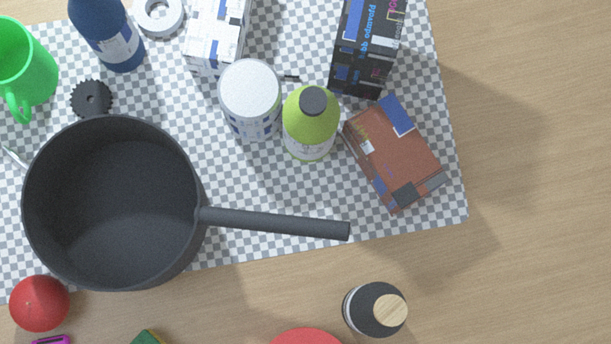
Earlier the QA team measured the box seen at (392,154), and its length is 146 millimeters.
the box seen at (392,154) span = 146 millimeters
